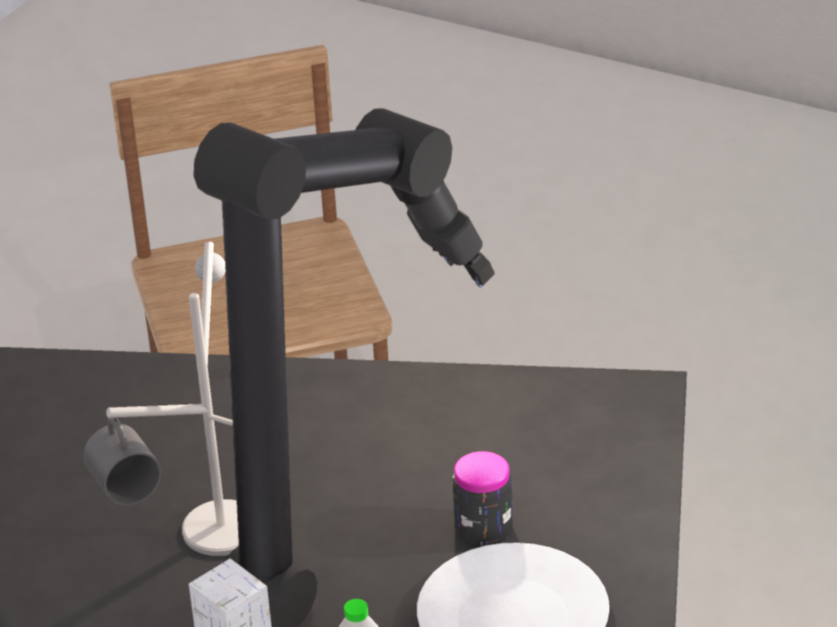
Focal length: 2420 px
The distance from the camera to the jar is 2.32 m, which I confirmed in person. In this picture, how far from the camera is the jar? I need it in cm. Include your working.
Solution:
Depth = 232.0 cm (your figure)
So the depth is 232.0 cm.
